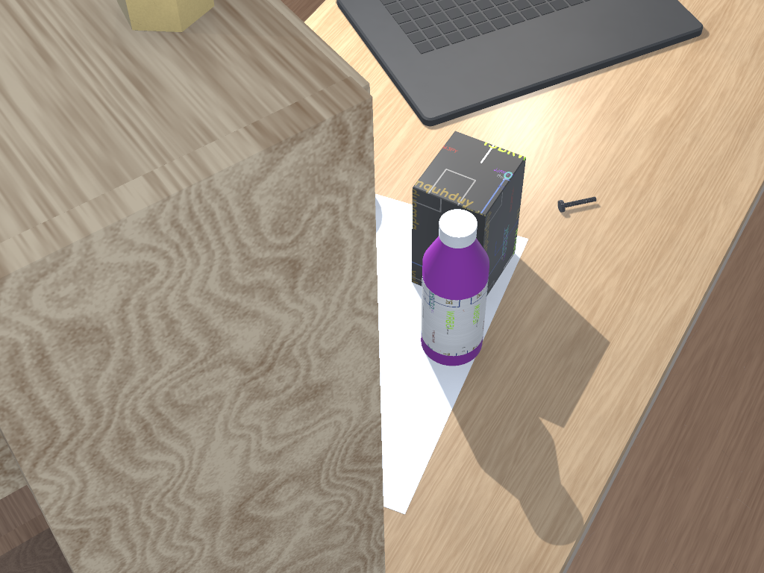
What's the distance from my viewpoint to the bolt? 111.5 cm.
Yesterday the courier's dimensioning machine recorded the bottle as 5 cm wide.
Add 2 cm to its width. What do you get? 7 cm.
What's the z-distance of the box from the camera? 91.7 cm.
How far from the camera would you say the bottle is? 88.1 cm.
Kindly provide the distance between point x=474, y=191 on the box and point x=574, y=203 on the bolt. 18 cm.
